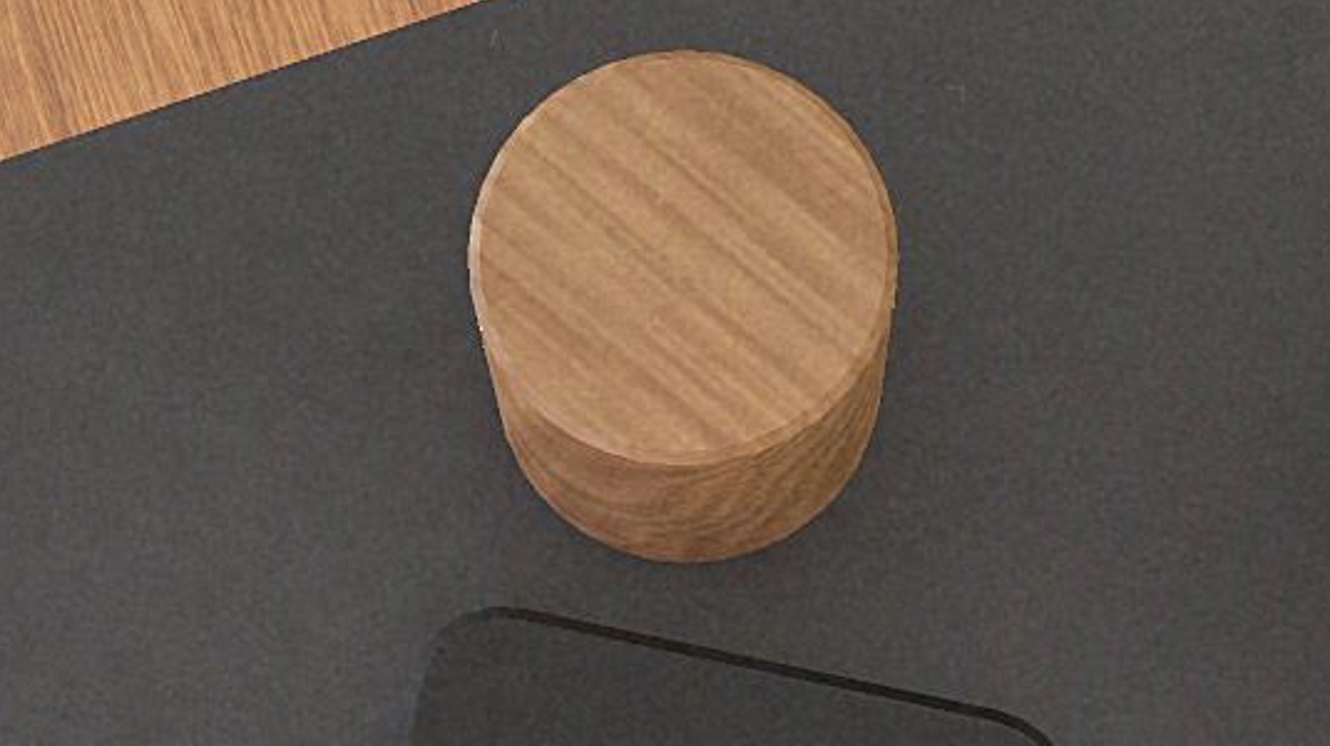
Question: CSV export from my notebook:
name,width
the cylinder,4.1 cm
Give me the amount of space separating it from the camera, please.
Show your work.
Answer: Real span = 4.1 cm (from the question)
Edges: (488, 353), (897, 255)
Span in the image = sqrt((897 - 488)^2 + (353 - 255)^2) = 421 px
Focal length ≈ 4140 px
Distance from the camera = focal length * real span / span in the image = 4140 * 4.1 / 421 = 40.3 cm
